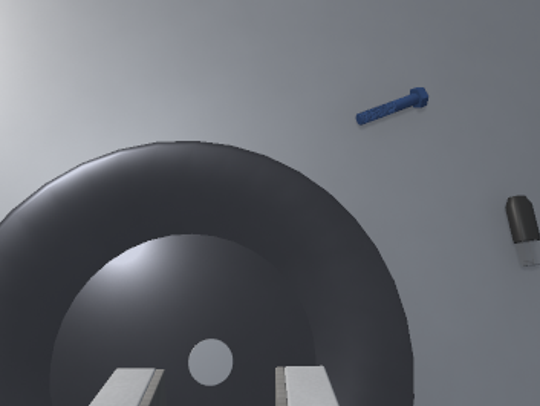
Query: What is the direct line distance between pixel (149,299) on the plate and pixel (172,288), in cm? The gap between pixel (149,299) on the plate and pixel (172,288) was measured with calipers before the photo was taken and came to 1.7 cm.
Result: 1.7 cm.
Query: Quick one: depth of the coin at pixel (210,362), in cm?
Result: Roughly 33.6 cm.
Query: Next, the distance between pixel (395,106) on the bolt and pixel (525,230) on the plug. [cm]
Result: Roughly 14.5 cm.
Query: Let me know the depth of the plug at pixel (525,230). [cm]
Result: Roughly 39.5 cm.
